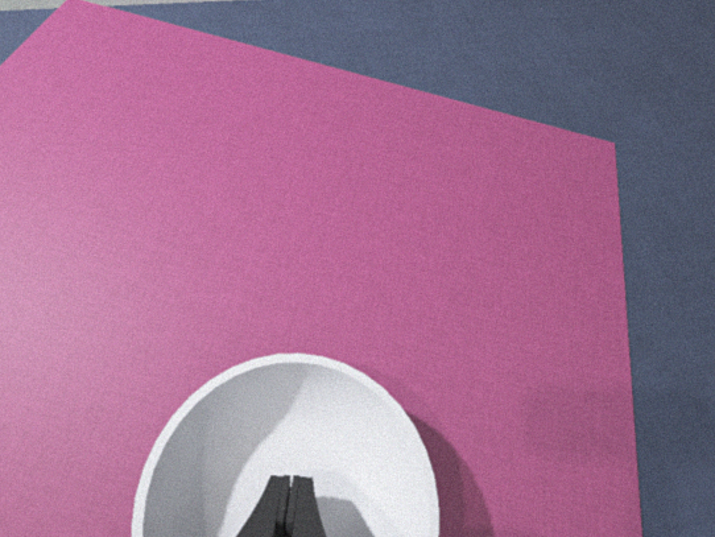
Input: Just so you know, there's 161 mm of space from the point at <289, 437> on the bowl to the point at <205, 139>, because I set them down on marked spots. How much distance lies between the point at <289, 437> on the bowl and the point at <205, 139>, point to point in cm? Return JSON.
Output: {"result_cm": 16.1}
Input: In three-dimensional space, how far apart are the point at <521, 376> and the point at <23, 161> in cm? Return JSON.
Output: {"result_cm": 26}
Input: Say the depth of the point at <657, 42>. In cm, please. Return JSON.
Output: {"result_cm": 33.1}
